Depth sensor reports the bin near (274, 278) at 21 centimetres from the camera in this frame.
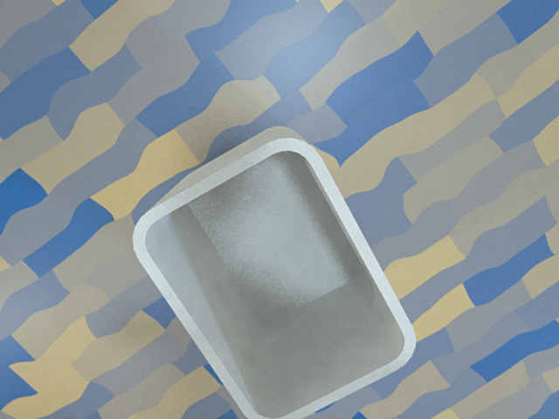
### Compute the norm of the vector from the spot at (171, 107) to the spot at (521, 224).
about 17.1 centimetres

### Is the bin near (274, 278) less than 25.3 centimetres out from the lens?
yes

